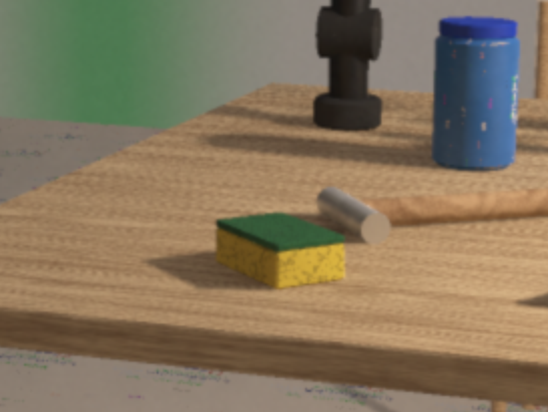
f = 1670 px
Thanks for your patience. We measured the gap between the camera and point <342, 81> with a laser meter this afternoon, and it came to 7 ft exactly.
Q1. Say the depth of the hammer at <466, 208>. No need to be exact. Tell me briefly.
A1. It's 5 ft away.

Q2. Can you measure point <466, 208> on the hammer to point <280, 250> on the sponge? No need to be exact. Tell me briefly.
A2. It comes to 1 ft.

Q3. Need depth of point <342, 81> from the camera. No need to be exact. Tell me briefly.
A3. You said it's 7 ft.

